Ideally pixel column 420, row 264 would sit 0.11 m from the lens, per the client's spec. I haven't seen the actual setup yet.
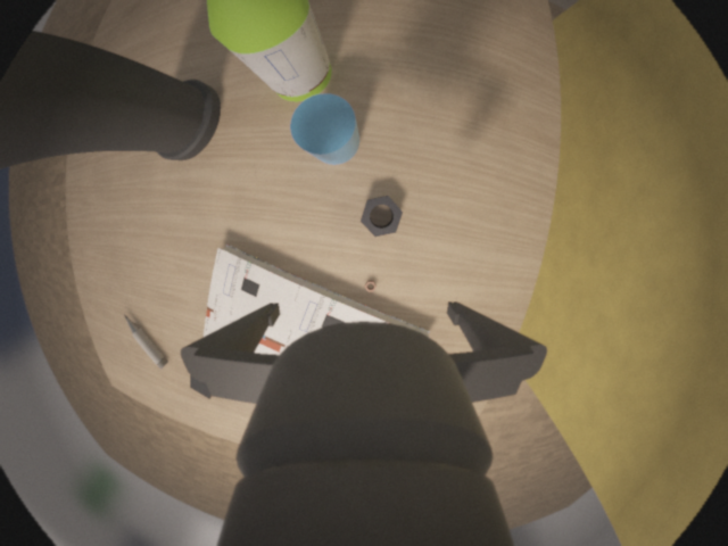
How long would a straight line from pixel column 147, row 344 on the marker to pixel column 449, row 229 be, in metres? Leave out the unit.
0.429

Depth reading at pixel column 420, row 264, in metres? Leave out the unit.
0.24

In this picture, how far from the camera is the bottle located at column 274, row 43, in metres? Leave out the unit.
0.096

